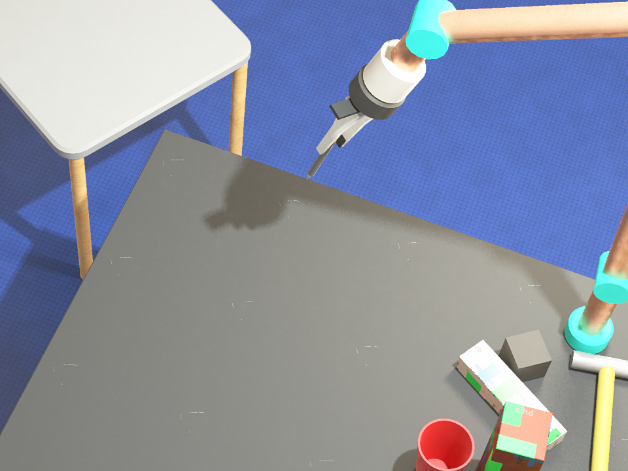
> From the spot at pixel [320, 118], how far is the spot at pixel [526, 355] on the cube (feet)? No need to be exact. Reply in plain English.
A string stretched from the spot at pixel [526, 355] on the cube to the spot at pixel [320, 118] would measure 4 feet.
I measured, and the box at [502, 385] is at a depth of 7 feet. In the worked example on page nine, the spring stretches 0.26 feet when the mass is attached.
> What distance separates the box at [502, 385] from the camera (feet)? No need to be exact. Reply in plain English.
Along the camera's viewing axis, the box at [502, 385] is 7 feet out.
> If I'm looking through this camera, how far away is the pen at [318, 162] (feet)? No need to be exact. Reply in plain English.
The pen at [318, 162] has a depth from the camera of 7 feet.
